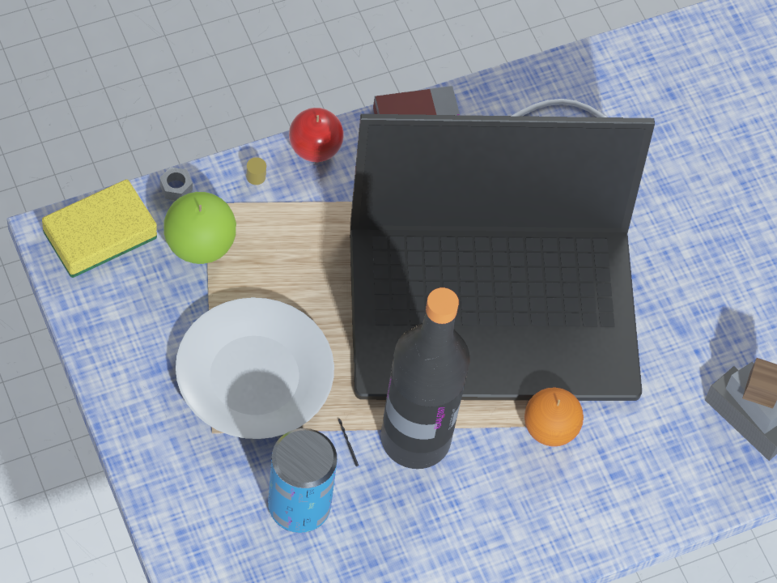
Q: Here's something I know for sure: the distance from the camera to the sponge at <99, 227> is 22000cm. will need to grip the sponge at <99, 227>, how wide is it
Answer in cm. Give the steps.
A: 22000cm can't be right, so I'll go by the picture.
Distance from the camera: about 261.8 cm
Edges: (85, 198), (113, 258)
Size in the image = sqrt((113 - 85)^2 + (258 - 198)^2) = 66 px
Focal length: about 2390 px
Physical size = distance from the camera * size in the image / focal length = 261.8 * 66 / 2390 = 7.2 cm
